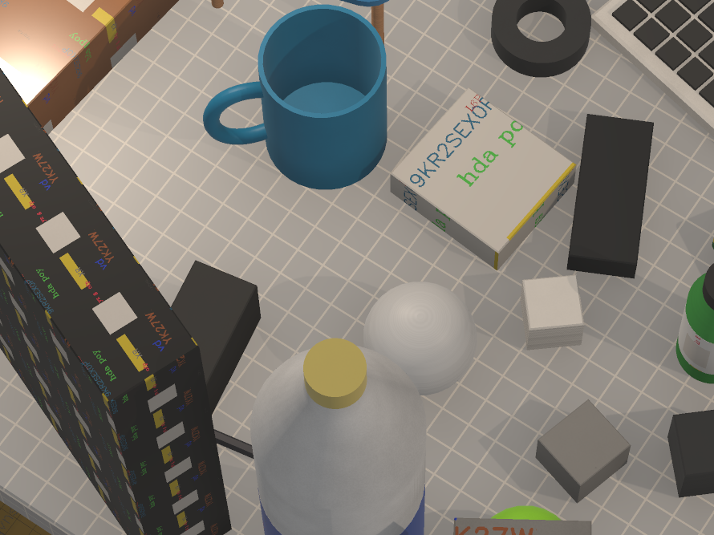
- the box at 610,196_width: 4 centimeters
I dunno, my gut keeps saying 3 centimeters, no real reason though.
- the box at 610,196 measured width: 4 centimeters
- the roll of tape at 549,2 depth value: 171 centimeters
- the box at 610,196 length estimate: 10 centimeters
